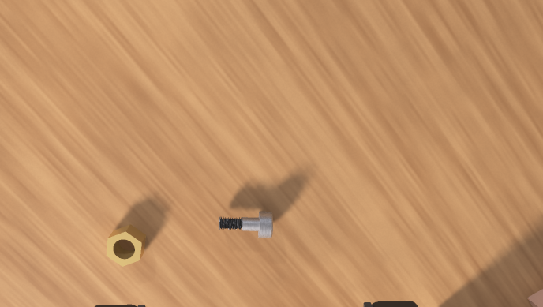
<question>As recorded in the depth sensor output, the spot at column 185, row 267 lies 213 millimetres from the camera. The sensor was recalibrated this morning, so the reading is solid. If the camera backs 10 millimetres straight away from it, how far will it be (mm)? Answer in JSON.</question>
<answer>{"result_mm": 223}</answer>
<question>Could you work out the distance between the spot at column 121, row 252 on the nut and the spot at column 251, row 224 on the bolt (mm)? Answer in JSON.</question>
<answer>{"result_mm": 72}</answer>
